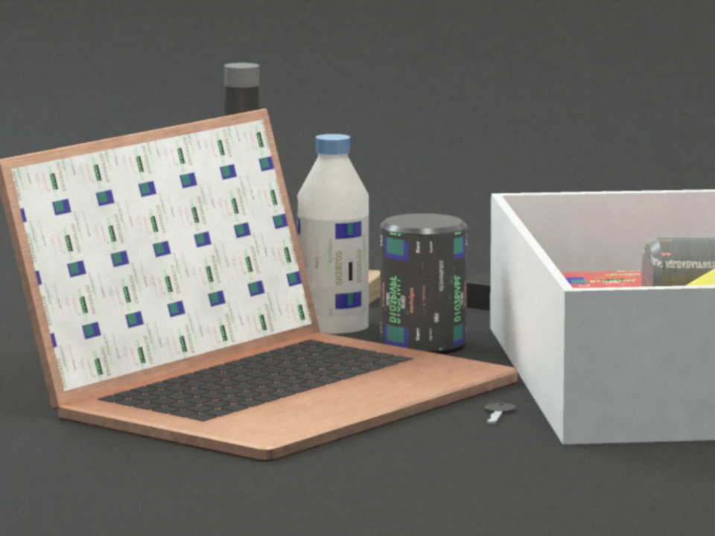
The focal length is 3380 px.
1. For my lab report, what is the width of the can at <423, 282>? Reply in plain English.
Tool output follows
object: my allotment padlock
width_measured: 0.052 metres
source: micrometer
In reality, the can at <423, 282> is 0.07 metres wide.
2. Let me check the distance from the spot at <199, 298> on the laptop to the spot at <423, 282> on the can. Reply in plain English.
A string stretched from the spot at <199, 298> on the laptop to the spot at <423, 282> on the can would measure 0.19 metres.
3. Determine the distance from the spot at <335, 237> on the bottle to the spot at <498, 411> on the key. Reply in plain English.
Measured point to point, the spot at <335, 237> on the bottle and the spot at <498, 411> on the key are 0.32 metres apart.
